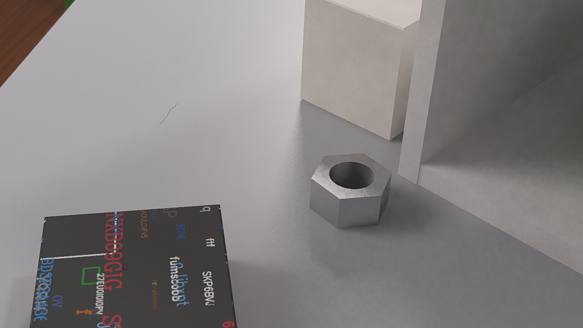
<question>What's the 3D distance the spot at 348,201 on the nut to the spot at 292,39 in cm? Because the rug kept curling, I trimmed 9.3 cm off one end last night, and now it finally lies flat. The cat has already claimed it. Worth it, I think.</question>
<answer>18.2 cm</answer>
